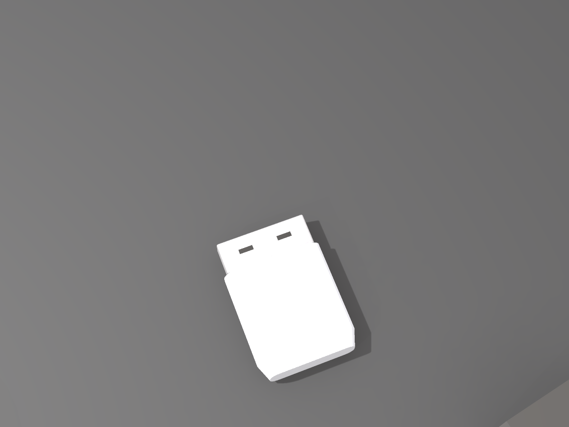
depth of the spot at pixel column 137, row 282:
0.335 meters
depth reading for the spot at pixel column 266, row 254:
0.33 meters
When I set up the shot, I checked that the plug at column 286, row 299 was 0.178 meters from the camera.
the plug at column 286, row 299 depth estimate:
0.178 meters
